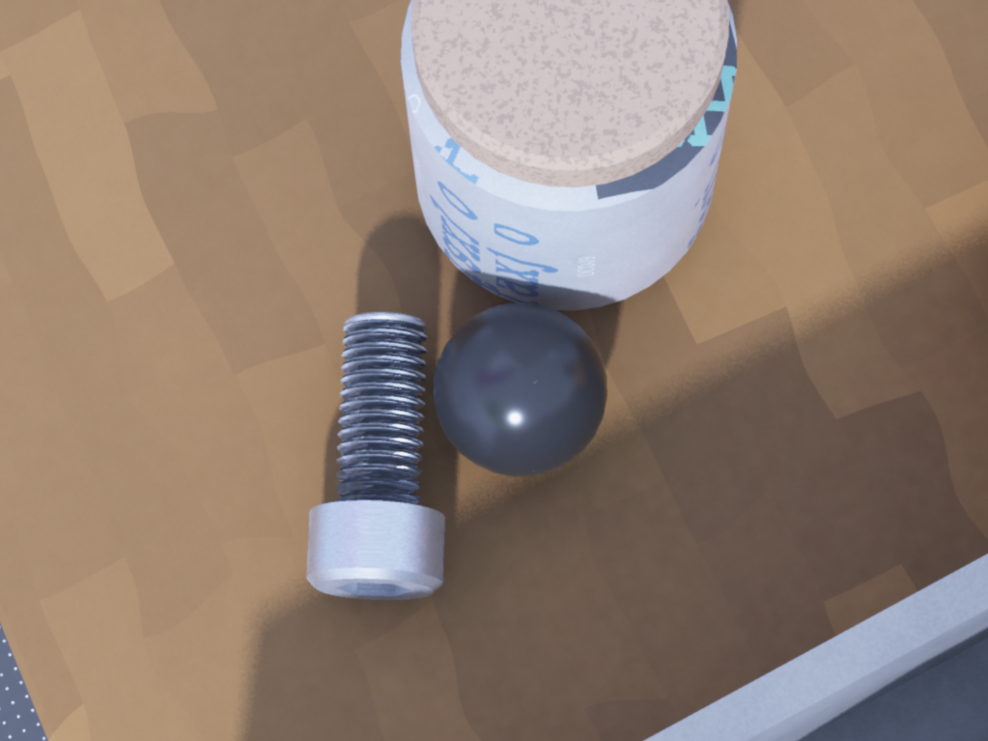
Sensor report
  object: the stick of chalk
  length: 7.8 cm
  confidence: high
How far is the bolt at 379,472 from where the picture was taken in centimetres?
65 cm
